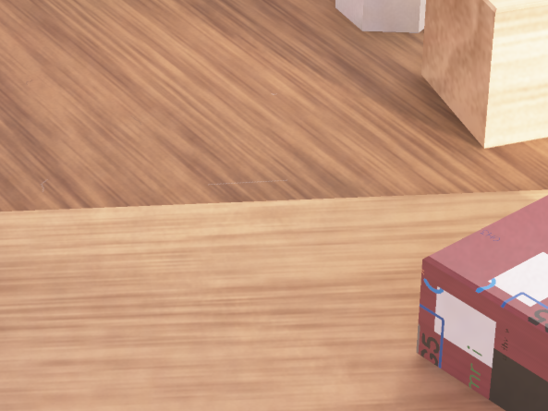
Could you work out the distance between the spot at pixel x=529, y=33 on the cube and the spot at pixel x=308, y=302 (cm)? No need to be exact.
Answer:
10
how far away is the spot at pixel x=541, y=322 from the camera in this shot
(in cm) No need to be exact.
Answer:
39
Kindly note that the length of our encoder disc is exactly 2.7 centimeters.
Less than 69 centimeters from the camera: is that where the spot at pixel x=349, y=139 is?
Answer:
yes
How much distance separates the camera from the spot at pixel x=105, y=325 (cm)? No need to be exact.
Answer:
43
